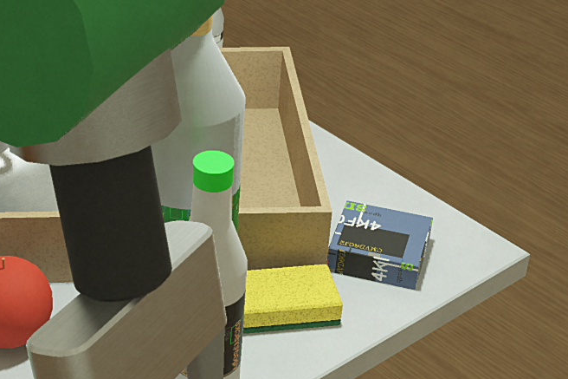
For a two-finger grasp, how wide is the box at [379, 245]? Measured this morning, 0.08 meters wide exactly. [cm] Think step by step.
Actual size = 8.0 cm (your figure)
Answer: 8.0 cm
